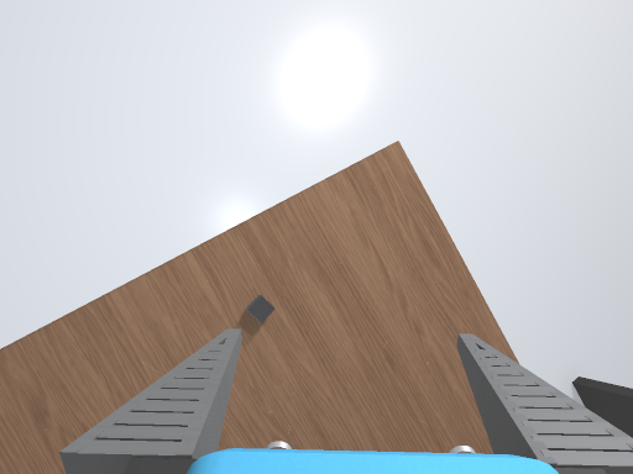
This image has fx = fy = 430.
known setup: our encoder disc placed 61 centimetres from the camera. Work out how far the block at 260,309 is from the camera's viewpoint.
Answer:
40.5 centimetres.
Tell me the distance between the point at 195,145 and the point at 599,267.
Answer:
130 centimetres.
